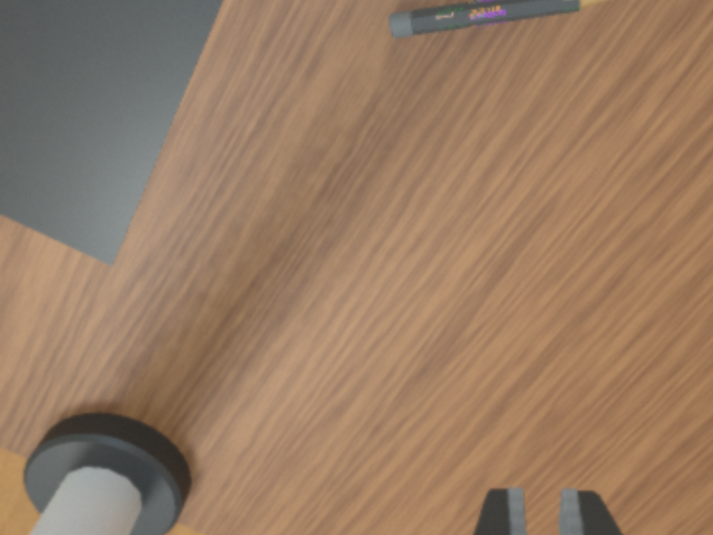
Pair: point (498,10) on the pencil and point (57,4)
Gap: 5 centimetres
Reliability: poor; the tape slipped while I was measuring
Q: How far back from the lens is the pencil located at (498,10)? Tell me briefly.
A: The distance from the camera to the pencil located at (498,10) is 30 centimetres.
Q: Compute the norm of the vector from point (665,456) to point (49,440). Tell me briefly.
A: The 3D distance between point (665,456) and point (49,440) comes to 34.4 centimetres.
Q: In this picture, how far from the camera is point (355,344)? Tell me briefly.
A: The distance from the camera to point (355,344) is 40.3 centimetres.
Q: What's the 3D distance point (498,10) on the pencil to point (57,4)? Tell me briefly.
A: A straight line from point (498,10) on the pencil to point (57,4) would be 18.5 centimetres long.
